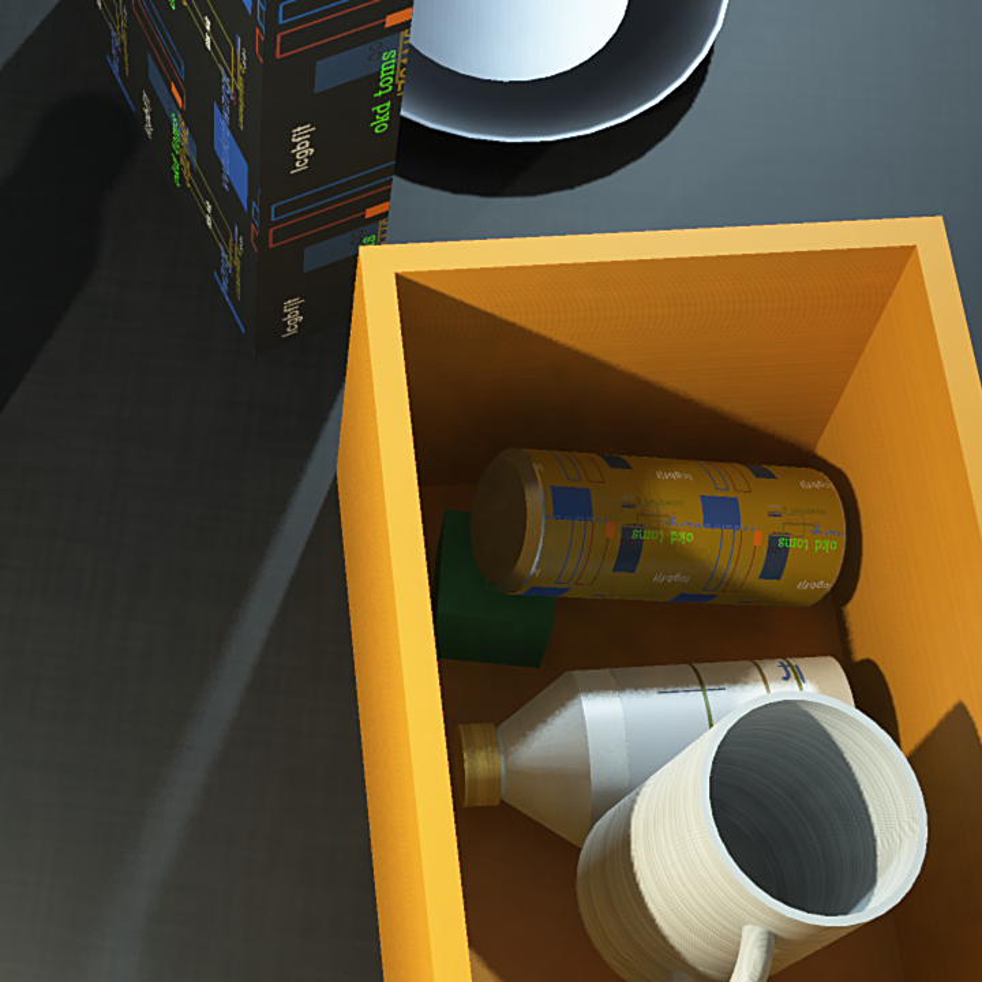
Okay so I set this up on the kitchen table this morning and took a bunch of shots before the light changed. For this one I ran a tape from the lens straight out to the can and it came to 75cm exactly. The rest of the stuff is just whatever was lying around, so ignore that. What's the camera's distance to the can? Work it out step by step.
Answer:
Distance = 75.0 cm (your figure)
So the depth is 75.0 cm.
